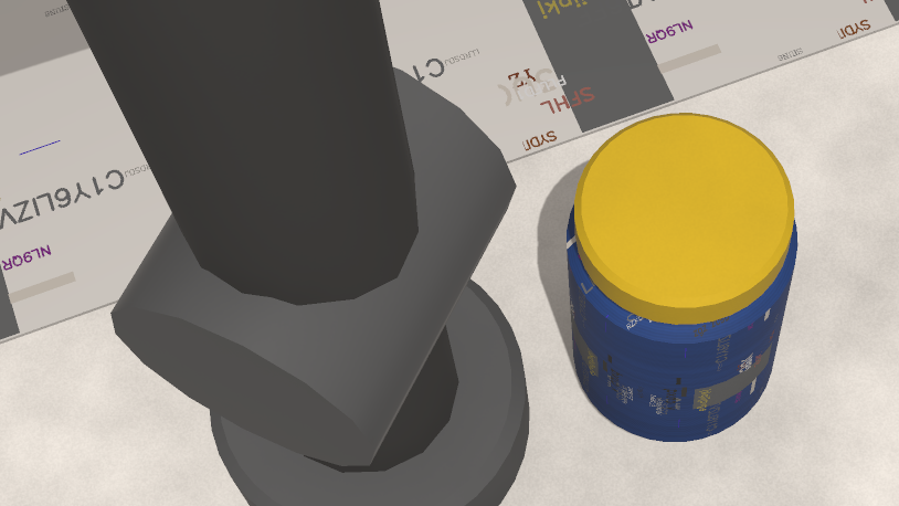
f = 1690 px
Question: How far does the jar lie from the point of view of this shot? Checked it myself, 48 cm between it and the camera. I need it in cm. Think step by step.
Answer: Distance from the camera: about 48.0 cm, as given
No estimate is needed, so the answer is 48.0 cm.
